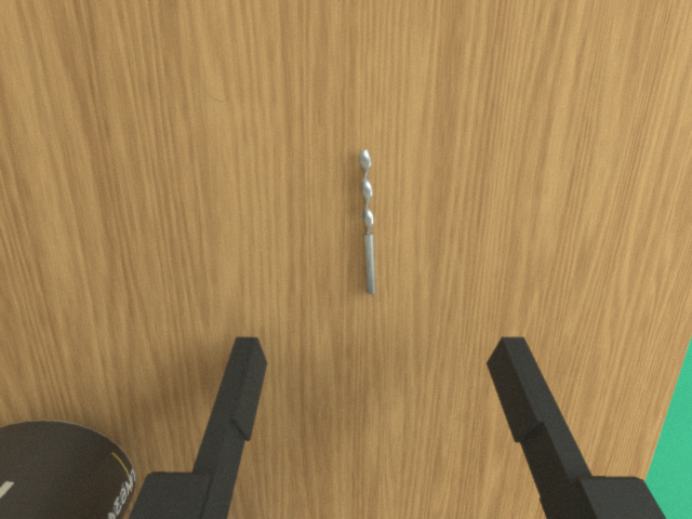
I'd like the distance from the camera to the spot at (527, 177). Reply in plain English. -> The depth of the spot at (527, 177) is 5.5in.
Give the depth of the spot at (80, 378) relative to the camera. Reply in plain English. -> The camera is separated from the spot at (80, 378) by 4.8in.
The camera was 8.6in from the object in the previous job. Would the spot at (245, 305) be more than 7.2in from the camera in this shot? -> No
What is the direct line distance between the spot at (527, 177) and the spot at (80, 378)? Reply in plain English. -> As the crow flies, the spot at (527, 177) to the spot at (80, 378) is 8.3in.
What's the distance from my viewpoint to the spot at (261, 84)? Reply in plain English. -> The z-distance from the camera to the spot at (261, 84) is 4.3in.
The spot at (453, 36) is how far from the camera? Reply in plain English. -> The range from the camera to the spot at (453, 36) is 4.6in.
